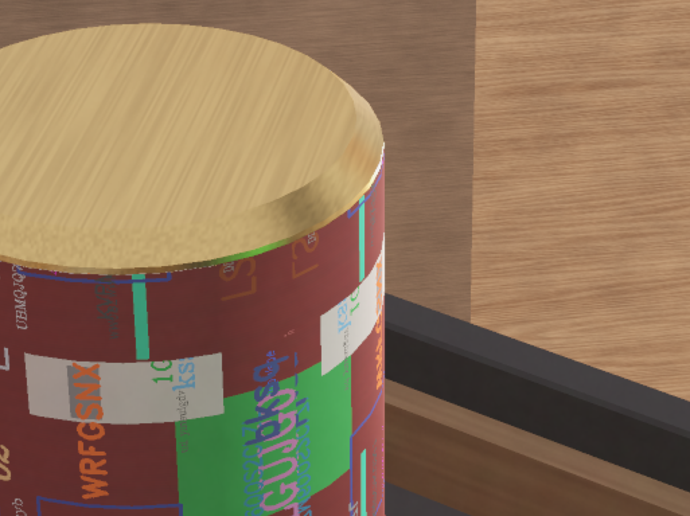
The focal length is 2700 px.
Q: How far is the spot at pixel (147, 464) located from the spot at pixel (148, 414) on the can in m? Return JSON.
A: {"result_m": 0.009}
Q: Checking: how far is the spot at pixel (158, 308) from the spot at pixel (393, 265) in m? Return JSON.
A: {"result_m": 1.761}
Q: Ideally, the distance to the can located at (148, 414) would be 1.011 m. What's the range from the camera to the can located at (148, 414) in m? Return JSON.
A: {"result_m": 0.384}
